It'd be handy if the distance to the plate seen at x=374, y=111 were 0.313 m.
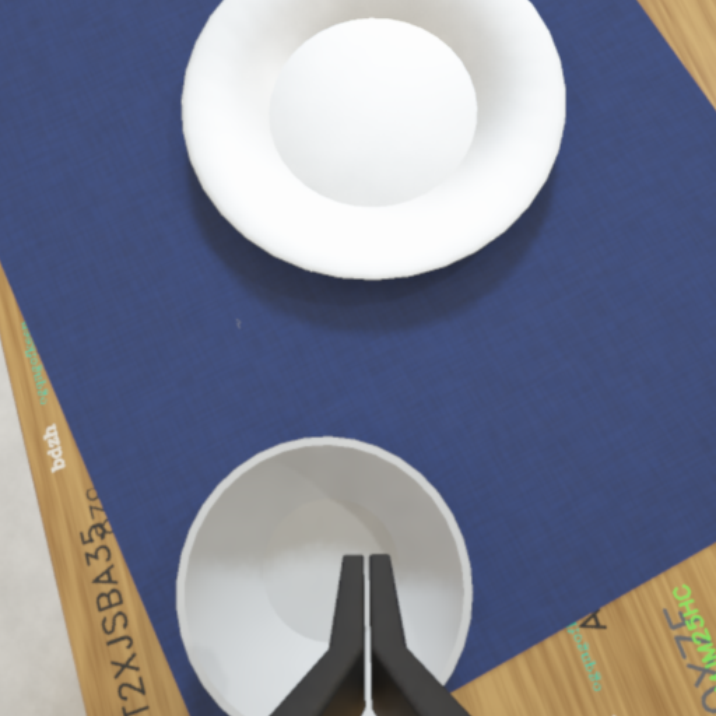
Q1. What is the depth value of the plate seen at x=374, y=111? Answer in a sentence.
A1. The camera depth at the plate seen at x=374, y=111 is 0.279 m.

